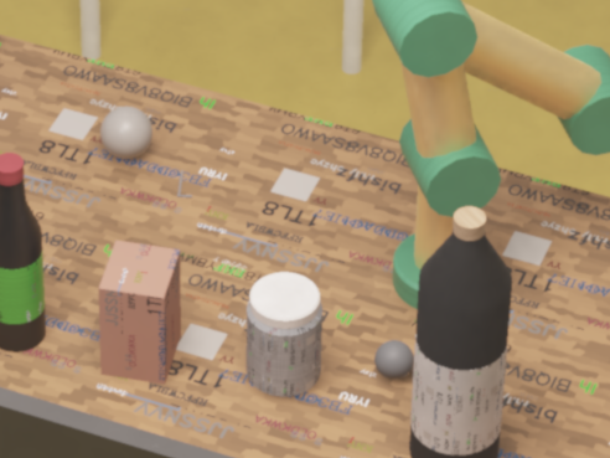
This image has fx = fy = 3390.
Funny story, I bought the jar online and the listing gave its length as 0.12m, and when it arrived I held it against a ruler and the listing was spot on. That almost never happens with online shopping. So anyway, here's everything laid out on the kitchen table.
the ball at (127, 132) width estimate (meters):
0.05
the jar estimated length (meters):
0.12
